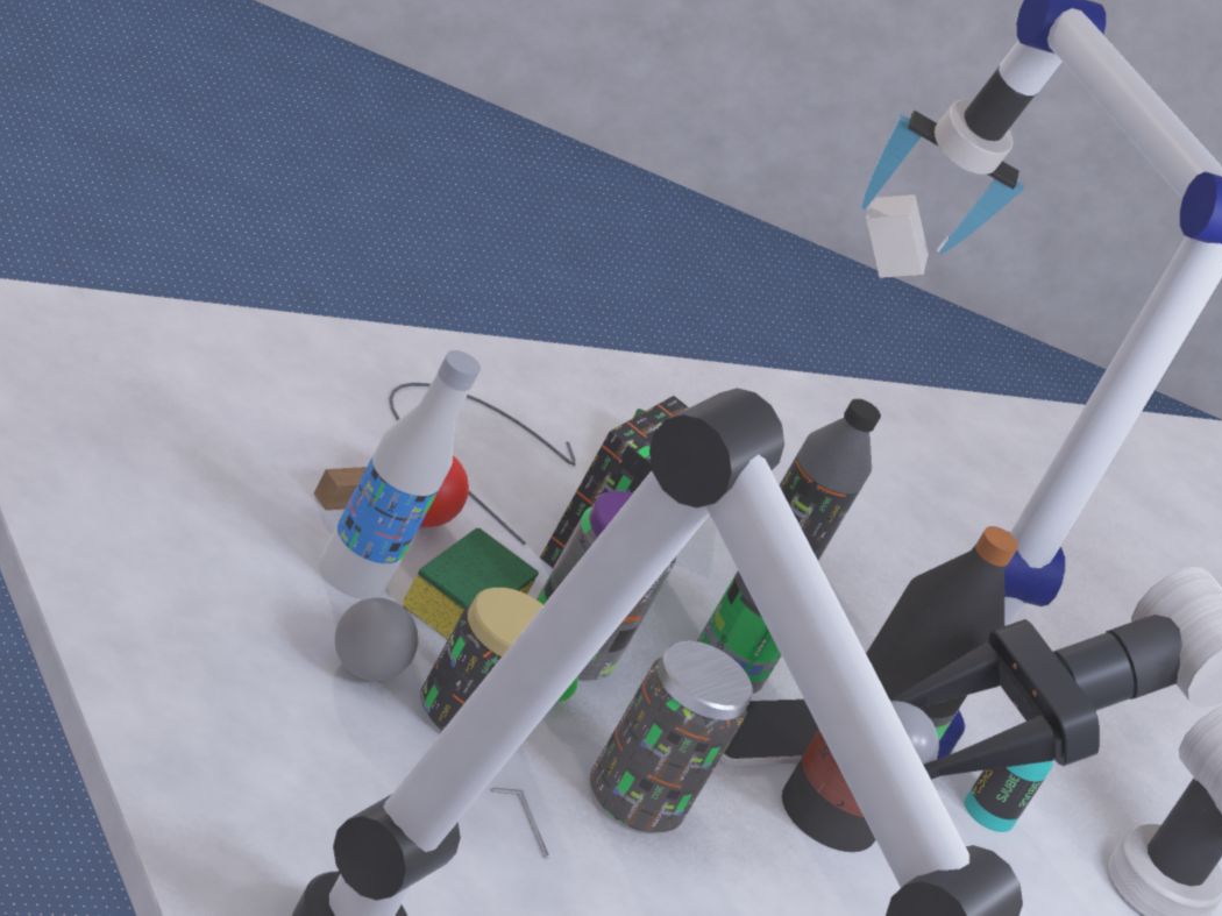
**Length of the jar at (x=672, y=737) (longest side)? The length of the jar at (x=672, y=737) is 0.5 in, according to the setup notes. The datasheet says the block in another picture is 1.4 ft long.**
That 0.5 in doesn't fit this picture. I'd estimate 0.5 ft.

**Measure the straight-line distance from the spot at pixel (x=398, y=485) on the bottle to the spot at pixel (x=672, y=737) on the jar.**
~1 ft.

